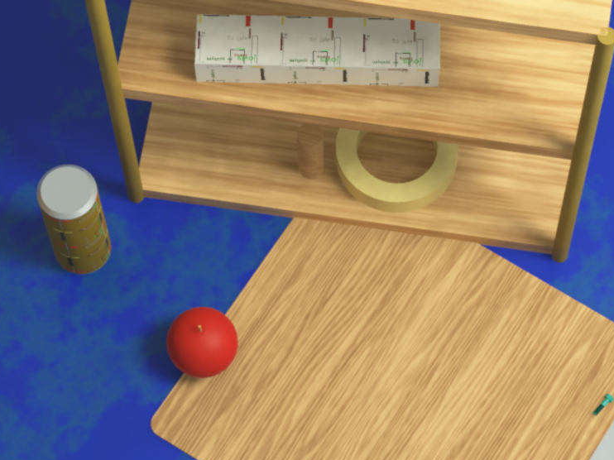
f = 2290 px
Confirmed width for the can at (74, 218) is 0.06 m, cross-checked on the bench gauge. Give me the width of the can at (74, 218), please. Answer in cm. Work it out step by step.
Actual size = 6.0 cm, as given
Answer: 6.0 cm
